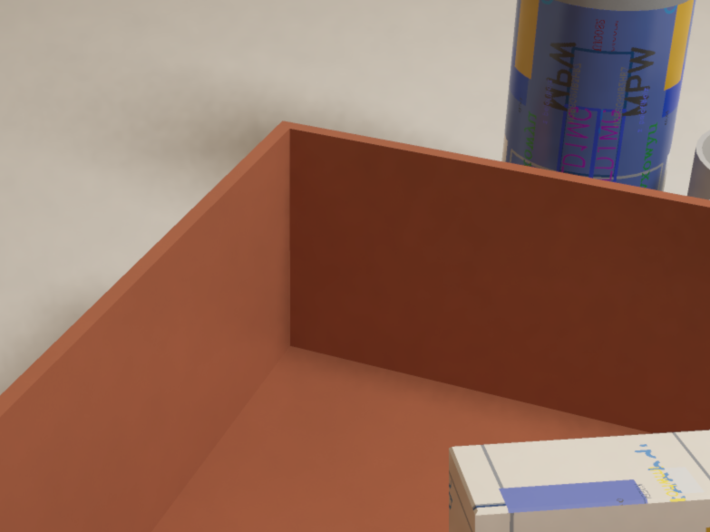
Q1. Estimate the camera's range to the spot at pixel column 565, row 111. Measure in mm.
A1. 639

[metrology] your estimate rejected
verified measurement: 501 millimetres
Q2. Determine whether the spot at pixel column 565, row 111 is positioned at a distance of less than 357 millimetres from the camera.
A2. no

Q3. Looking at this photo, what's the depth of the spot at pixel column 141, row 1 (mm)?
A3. 820

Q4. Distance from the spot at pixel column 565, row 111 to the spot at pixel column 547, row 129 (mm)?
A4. 12

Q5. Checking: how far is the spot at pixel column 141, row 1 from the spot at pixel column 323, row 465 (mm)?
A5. 469

